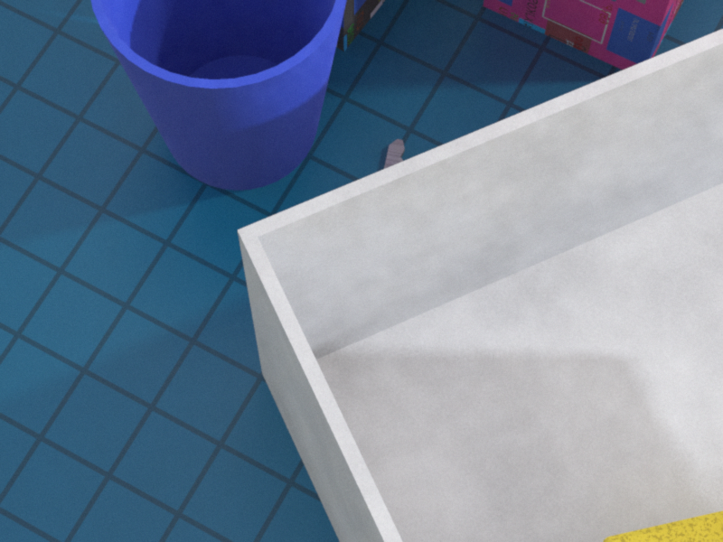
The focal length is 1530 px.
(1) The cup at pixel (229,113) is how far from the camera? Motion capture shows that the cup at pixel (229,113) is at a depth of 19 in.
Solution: The depth of the cup at pixel (229,113) is 19 in.
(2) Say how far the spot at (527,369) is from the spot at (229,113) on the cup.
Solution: In the real scene, the spot at (229,113) on the cup and the spot at (527,369) are separated by 5.4 in, point to point.
